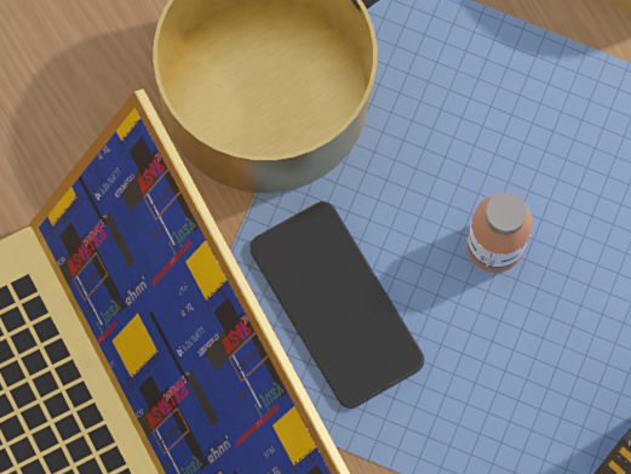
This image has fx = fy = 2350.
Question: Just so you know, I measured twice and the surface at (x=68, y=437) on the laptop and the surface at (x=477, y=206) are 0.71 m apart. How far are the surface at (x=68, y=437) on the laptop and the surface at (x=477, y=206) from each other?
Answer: 0.71 m

